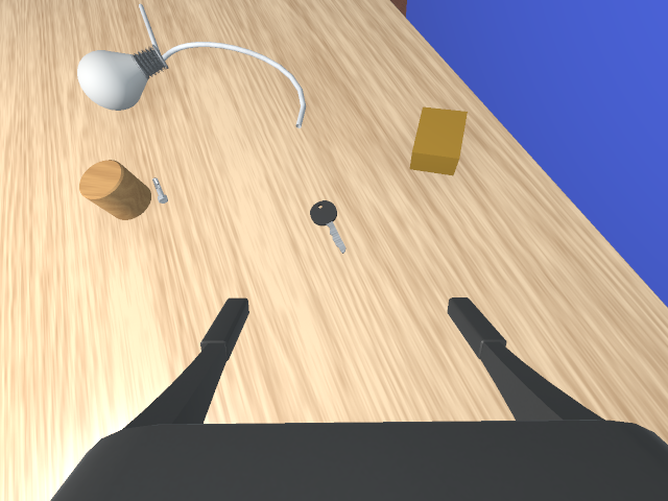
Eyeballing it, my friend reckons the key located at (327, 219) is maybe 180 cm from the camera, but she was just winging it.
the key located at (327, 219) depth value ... 27.6 cm.
